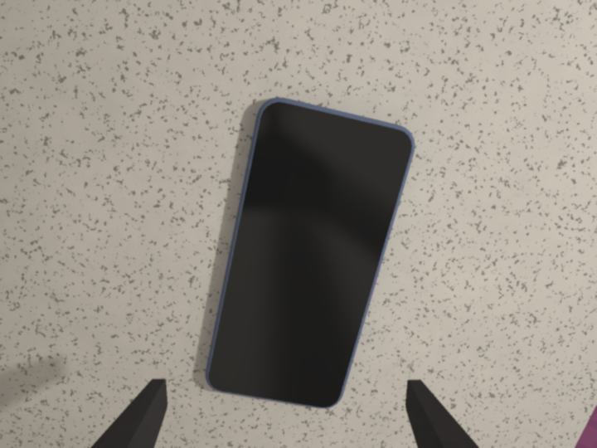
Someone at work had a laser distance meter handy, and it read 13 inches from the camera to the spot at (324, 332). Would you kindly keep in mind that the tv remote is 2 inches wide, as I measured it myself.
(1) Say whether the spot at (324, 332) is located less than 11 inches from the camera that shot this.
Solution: No
